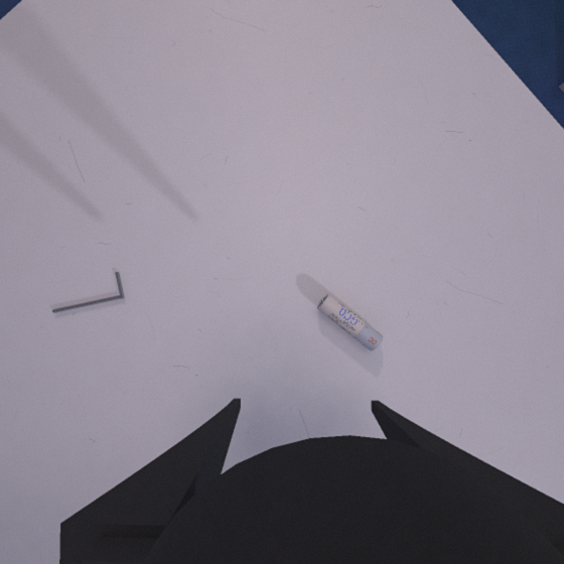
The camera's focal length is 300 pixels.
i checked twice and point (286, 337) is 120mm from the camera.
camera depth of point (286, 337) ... 120mm
